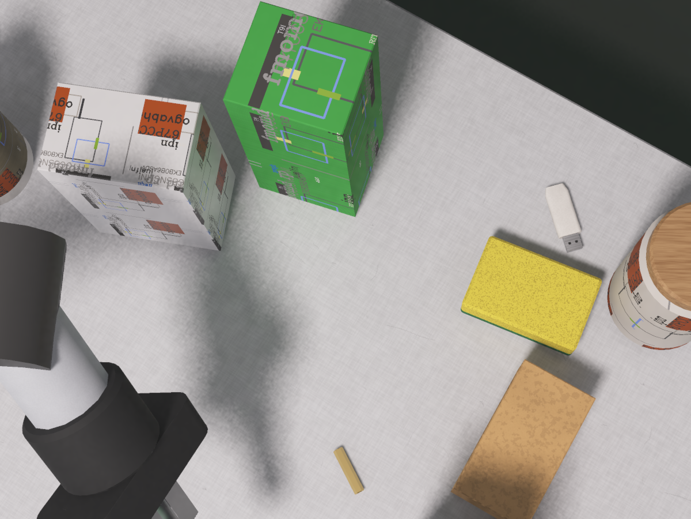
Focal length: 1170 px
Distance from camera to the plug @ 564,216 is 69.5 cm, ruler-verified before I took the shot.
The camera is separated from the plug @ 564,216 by 69.5 cm.
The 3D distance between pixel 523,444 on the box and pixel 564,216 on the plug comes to 14.6 cm.
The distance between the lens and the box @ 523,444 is 62.7 cm.
